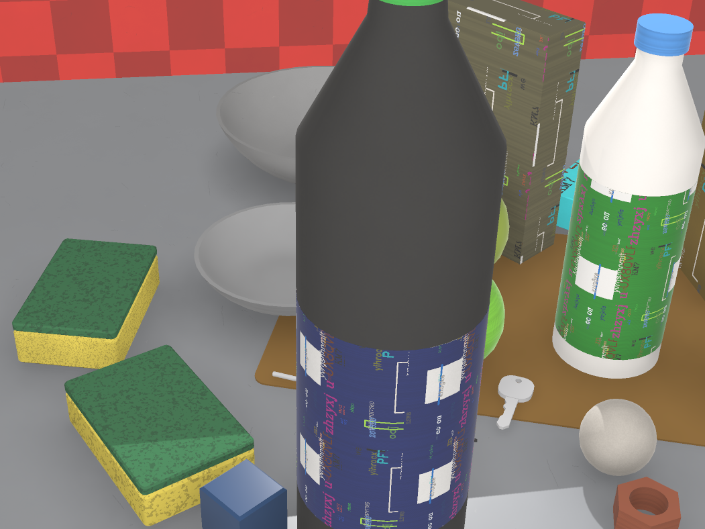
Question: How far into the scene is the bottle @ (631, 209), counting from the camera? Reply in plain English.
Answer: Looks like 63.5cm.

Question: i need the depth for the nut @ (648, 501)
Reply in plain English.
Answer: I'd estimate 60.4cm.

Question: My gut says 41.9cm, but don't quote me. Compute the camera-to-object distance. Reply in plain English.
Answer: Its depth is about 60.4cm.

